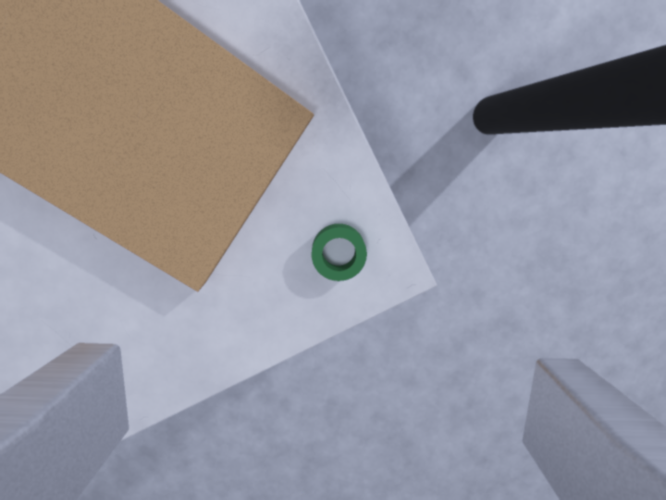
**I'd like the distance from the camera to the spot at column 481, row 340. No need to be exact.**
44 inches

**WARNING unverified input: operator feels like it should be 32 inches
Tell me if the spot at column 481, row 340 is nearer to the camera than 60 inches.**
yes

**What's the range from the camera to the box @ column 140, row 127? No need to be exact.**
13 inches

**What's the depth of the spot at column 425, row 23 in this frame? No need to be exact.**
36 inches

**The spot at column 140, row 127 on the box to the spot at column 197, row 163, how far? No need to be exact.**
2 inches

